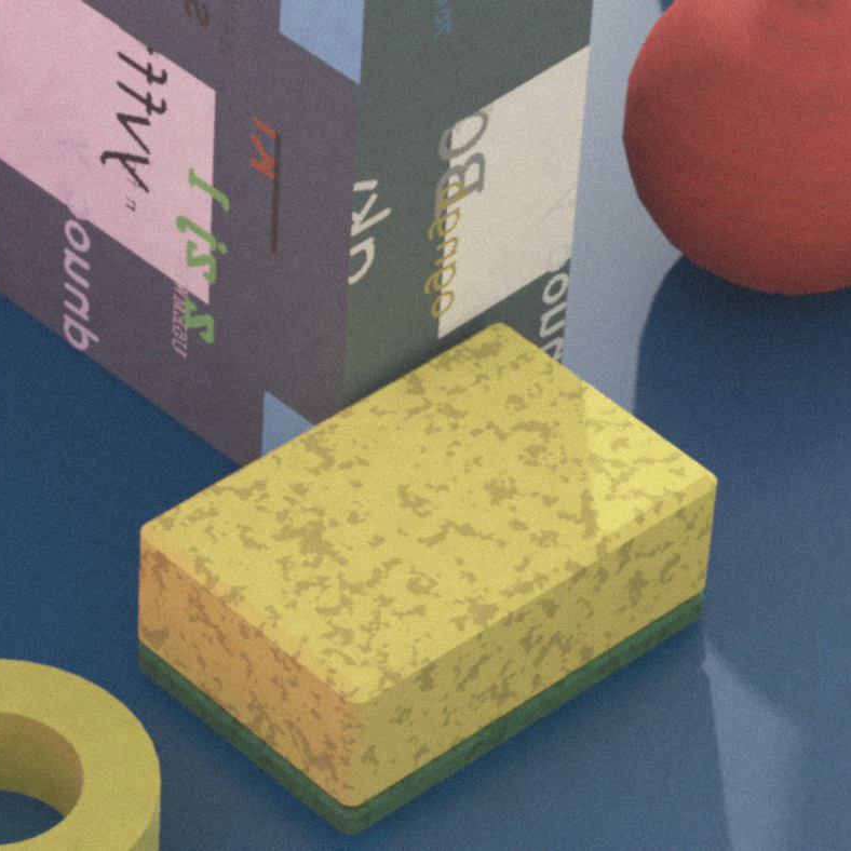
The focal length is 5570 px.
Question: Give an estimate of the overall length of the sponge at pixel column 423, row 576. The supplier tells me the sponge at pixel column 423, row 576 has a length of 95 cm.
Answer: About 95 millimeters, going by the photo. Is 95 cm a typo?

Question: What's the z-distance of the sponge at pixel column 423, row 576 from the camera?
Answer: About 959 millimeters

